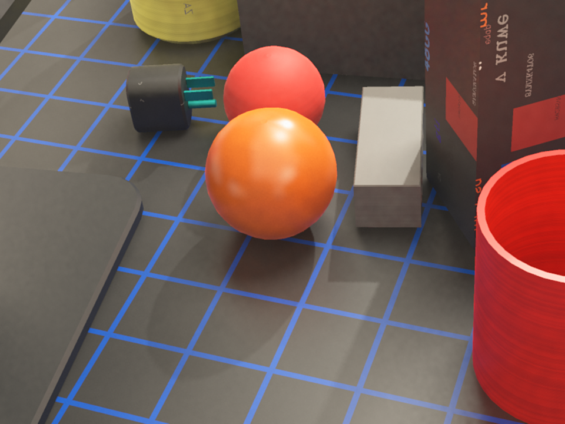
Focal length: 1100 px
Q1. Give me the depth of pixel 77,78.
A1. 69.6 cm

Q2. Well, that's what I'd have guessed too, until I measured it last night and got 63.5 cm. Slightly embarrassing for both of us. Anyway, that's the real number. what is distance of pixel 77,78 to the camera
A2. 63.5 cm

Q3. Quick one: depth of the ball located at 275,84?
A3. 53.4 cm

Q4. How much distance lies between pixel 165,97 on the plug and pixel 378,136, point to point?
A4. 11.6 cm

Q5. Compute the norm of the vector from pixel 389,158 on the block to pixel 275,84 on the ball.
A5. 6.8 cm

